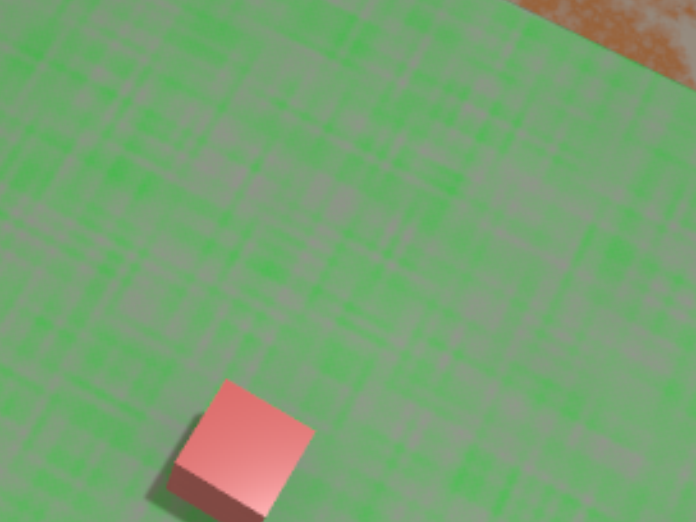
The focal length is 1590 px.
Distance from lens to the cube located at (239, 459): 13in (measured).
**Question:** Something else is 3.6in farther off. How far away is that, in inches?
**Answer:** 16.6in.

